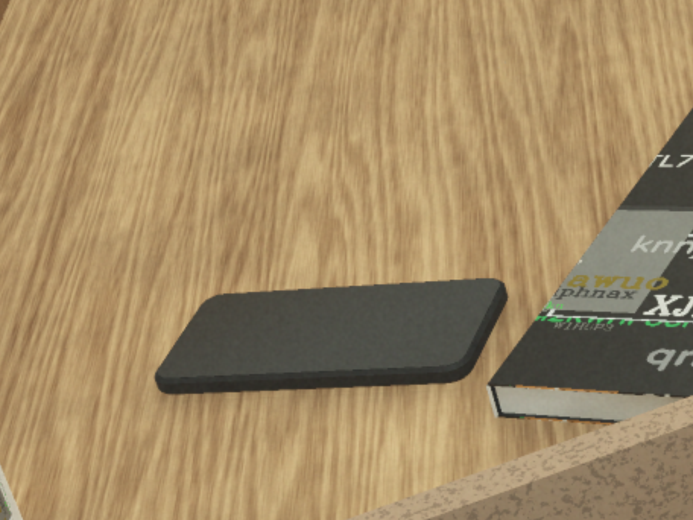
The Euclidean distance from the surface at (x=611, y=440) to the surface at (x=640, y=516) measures 2.5 centimeters.
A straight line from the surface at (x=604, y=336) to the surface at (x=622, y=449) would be 25.7 centimeters long.
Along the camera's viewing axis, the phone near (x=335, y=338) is 99.3 centimeters out.
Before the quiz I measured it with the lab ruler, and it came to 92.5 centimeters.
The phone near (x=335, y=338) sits 92.5 centimeters from the camera.
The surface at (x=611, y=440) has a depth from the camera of 62.7 centimeters.
